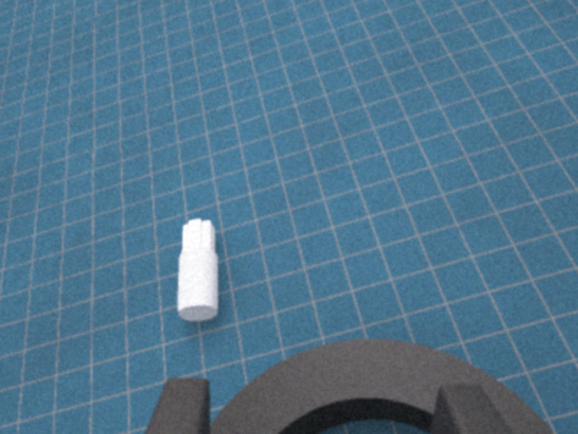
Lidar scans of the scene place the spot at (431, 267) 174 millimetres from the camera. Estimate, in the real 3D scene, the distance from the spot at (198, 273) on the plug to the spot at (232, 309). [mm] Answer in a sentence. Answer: In the real scene, the spot at (198, 273) on the plug and the spot at (232, 309) are separated by 16 millimetres, point to point.
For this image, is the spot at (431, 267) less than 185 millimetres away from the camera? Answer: Yes
